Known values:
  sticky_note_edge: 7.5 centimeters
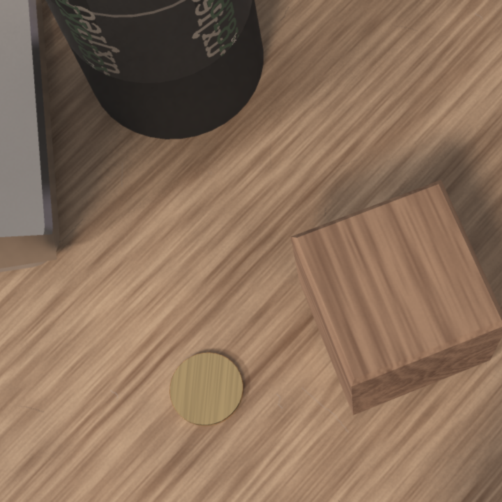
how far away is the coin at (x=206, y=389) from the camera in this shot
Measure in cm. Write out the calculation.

Actual span ~ 2.3 cm
Opposite edges: (169, 389), (243, 389)
Span in pixels = 243 - 169 = 74 px
Focal length ~ 1070 px
Distance = focal length * actual span / span in pixels = 1070 * 2.3 / 74 = 33.3 cm
